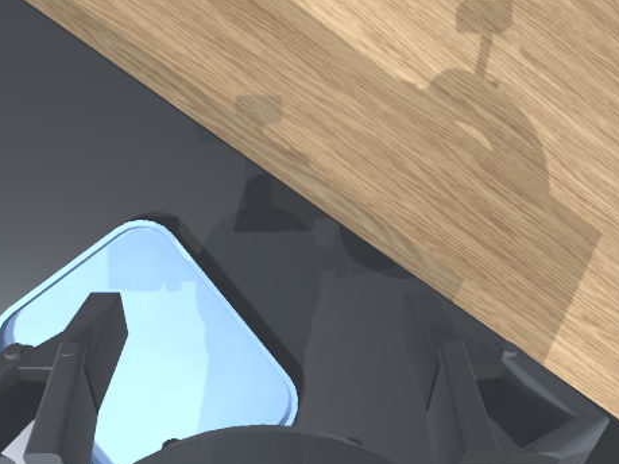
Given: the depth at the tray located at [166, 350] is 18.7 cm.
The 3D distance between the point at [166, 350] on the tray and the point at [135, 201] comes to 6.7 cm.
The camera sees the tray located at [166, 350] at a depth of 18.7 cm.
